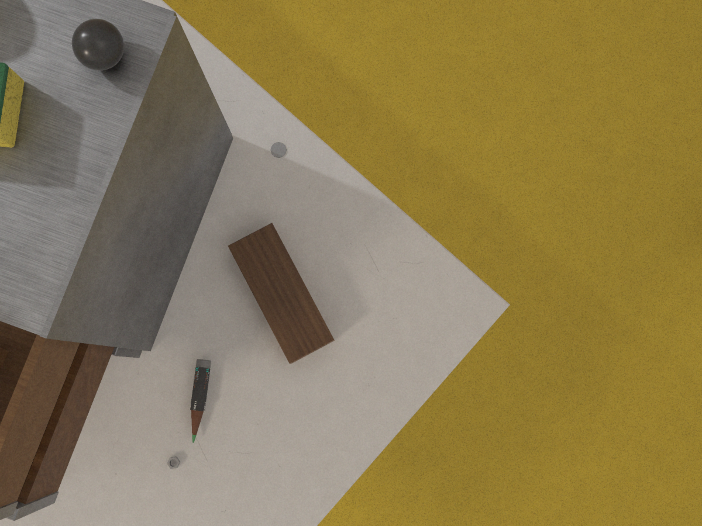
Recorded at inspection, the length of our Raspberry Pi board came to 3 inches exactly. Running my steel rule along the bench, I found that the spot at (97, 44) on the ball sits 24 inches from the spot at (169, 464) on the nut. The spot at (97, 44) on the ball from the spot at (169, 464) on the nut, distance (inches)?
24 inches
